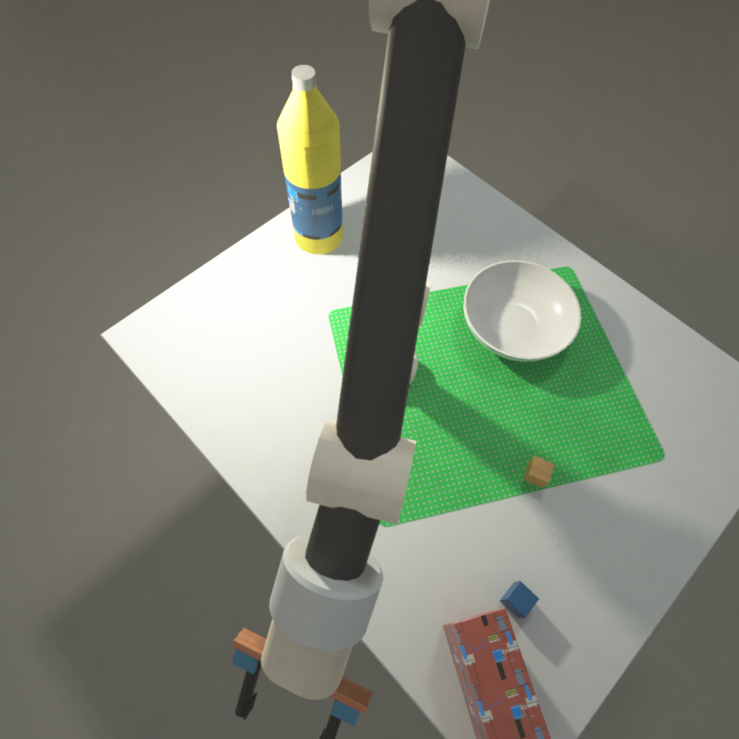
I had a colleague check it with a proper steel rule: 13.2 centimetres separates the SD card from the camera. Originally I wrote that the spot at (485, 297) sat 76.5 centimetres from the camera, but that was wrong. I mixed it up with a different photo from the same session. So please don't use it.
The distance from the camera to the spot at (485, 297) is 89 centimetres.
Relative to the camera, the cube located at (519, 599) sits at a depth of 66.6 centimetres.
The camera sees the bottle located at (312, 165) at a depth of 76 centimetres.
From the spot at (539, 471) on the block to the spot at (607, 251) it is 160.1 centimetres.
